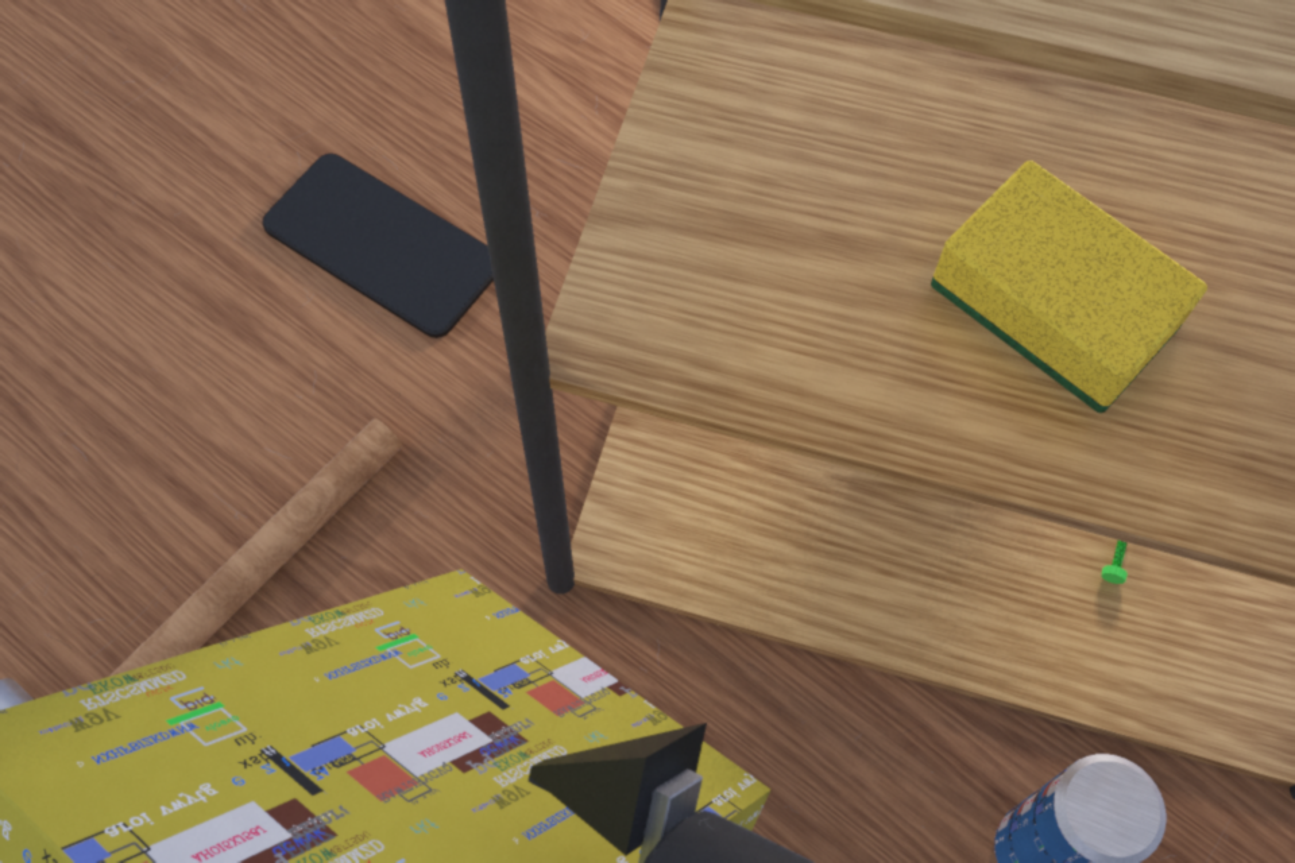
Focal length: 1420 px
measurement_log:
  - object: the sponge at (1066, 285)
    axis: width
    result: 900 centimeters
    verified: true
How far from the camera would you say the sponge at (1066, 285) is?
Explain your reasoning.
900 centimeters can't be right, so I'll go by the picture.
Physical size ≈ 9.5 cm
Opposite edges: (974, 213), (1158, 353)
Size in the image = √((1158 - 974)² + (353 - 213)²) = 231 px
Depth = focal length · physical size / size in the image = 1420 · 9.5 / 231 = 58.4 cm
